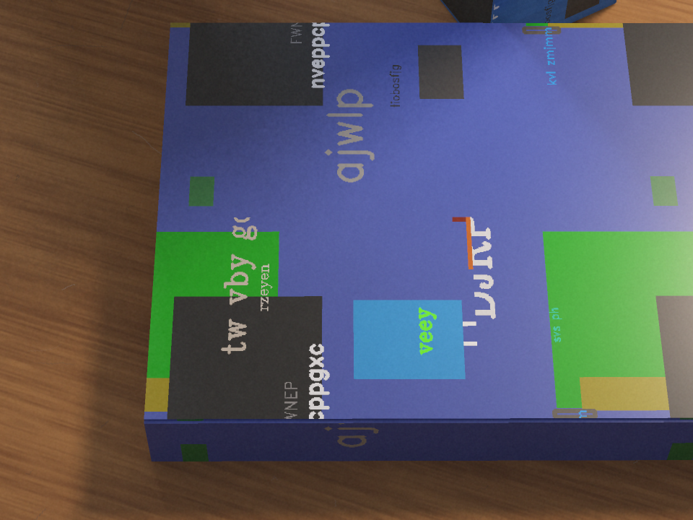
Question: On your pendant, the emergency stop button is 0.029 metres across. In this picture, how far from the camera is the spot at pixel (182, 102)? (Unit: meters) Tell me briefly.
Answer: 0.611 metres.

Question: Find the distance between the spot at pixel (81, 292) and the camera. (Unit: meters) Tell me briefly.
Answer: 0.599 metres from the camera.

